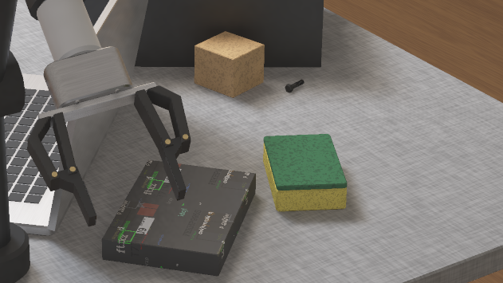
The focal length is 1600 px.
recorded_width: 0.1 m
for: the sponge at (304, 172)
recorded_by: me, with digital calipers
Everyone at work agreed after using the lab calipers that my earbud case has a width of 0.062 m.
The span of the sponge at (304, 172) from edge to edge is 0.1 m.
